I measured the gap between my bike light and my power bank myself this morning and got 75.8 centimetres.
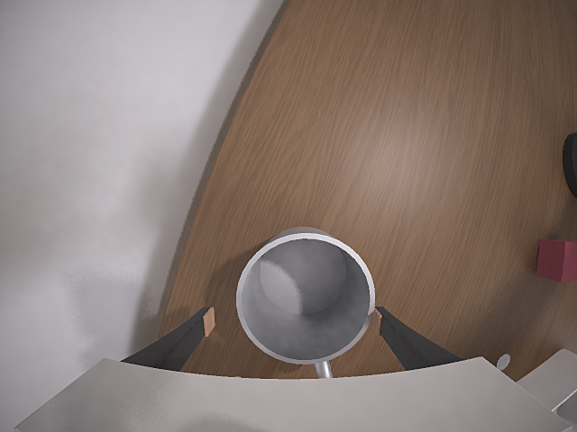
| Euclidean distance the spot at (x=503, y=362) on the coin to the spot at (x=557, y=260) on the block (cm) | 12.8 |
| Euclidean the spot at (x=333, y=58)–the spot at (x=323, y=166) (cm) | 10.7 |
